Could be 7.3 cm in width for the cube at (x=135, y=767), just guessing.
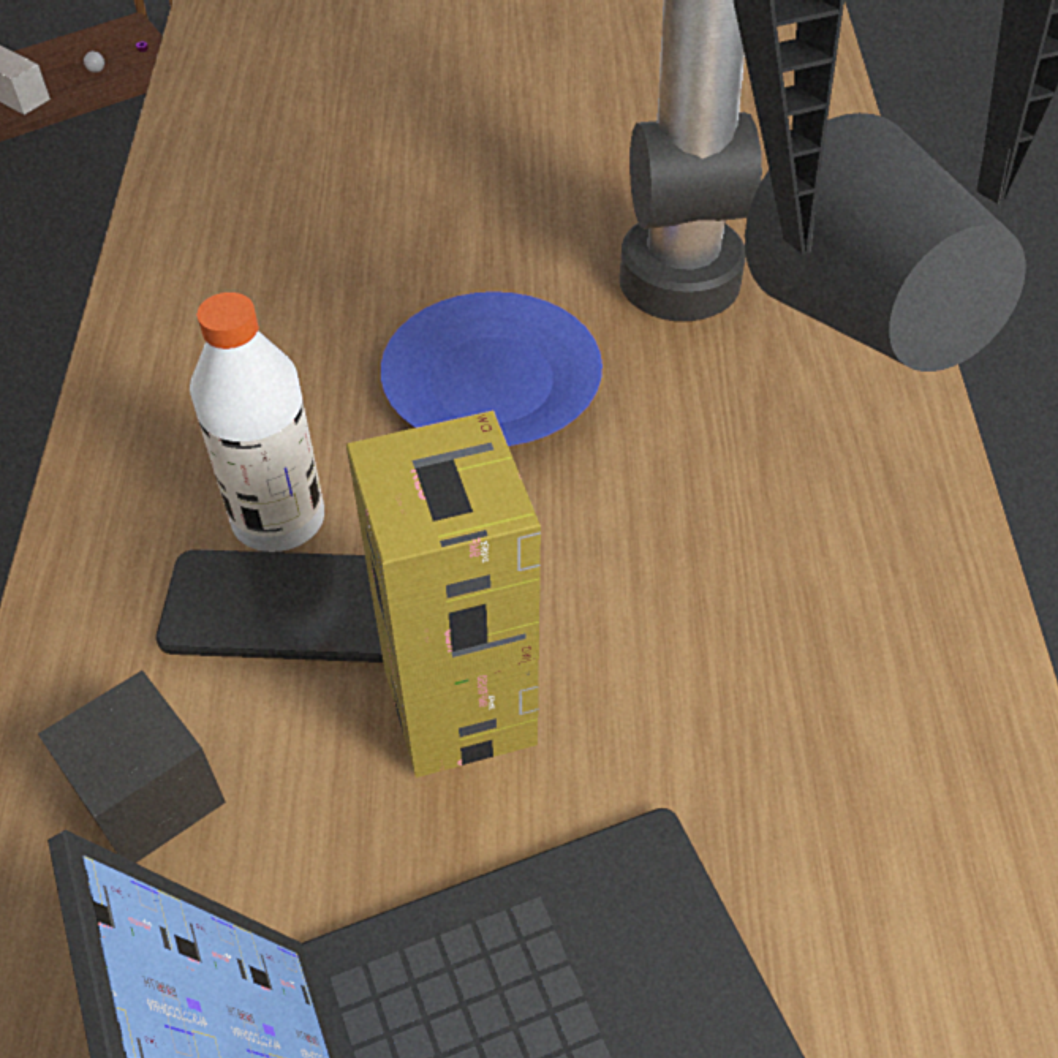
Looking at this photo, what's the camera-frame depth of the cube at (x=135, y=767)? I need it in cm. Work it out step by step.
Physical size ≈ 6.0 cm
Opposite edges: (83, 801), (188, 730)
Size in the image = √((188 − 83)² + (801 − 730)²) = 127 px
Focal length ≈ 1240 px
Depth = focal length × physical size ÷ size in the image = 1240 × 6.0 ÷ 127 = 58.6 cm
